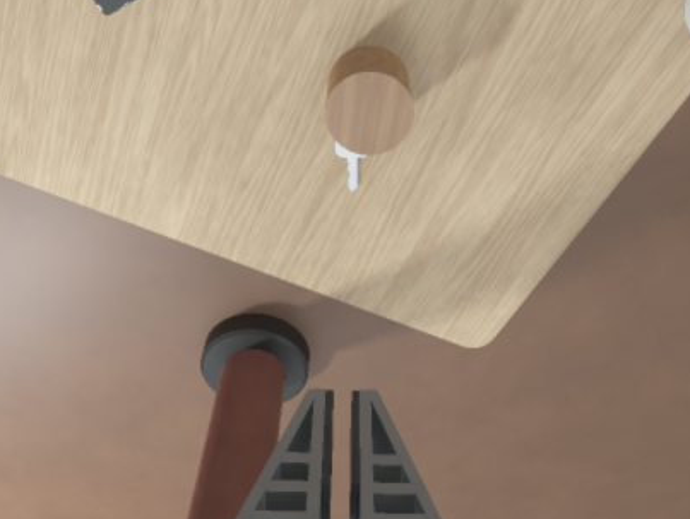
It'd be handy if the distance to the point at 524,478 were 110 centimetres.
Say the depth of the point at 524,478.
I'd estimate 66.9 centimetres.
